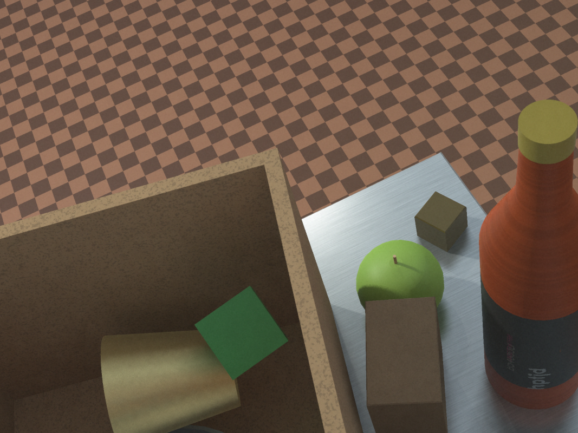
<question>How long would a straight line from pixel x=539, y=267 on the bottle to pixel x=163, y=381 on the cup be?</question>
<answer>Approximately 277 millimetres</answer>
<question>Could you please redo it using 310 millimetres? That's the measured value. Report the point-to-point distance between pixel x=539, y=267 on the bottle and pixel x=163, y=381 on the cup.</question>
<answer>310 millimetres</answer>
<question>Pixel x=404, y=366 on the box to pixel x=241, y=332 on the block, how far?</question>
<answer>Approximately 136 millimetres</answer>
